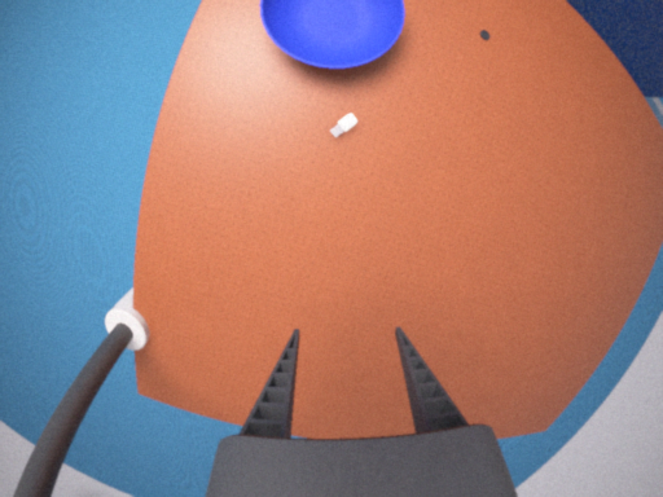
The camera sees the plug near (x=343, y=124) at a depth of 360 millimeters.
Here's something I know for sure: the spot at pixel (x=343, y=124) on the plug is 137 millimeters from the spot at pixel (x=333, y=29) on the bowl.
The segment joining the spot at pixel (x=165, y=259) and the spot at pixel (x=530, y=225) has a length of 616 millimeters.
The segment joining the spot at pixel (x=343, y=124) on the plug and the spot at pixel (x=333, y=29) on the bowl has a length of 137 millimeters.
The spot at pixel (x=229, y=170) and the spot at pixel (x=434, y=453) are 382 millimeters apart.
